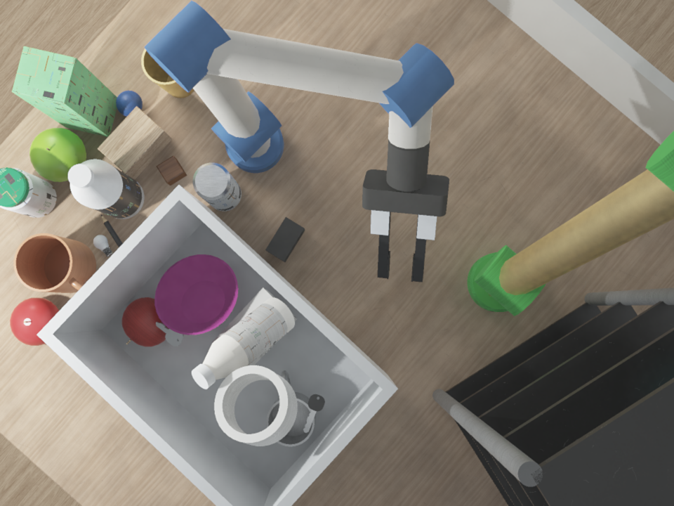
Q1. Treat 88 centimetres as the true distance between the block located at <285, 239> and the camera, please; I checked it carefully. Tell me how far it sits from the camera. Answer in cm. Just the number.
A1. 88

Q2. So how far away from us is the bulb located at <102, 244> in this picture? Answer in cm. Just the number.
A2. 89.1

